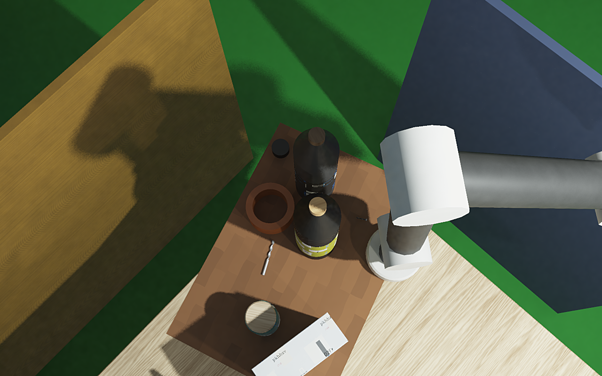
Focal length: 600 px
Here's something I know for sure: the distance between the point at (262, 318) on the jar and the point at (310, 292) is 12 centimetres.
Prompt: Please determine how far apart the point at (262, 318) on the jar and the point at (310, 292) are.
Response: 12 centimetres

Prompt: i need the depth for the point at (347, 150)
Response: 172.3 centimetres

